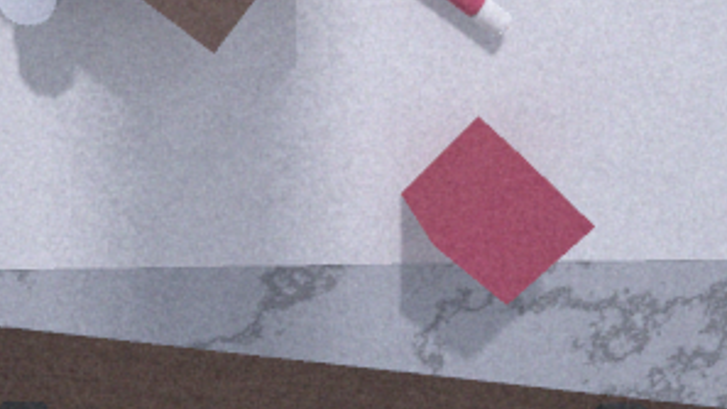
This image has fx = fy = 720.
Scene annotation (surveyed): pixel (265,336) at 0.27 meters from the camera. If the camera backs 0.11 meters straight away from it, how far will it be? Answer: 0.38 meters.
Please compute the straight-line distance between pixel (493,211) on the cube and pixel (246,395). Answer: 0.89 meters.
